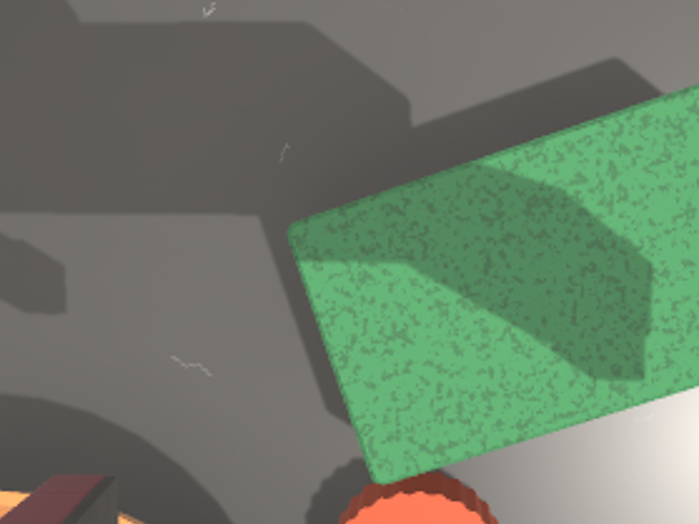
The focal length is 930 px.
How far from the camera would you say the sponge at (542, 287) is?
19 cm
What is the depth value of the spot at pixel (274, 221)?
22 cm
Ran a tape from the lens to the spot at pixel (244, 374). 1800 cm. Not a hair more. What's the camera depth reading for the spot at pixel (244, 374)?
Roughly 23 cm. The 1800 cm figure must have the wrong number or unit.
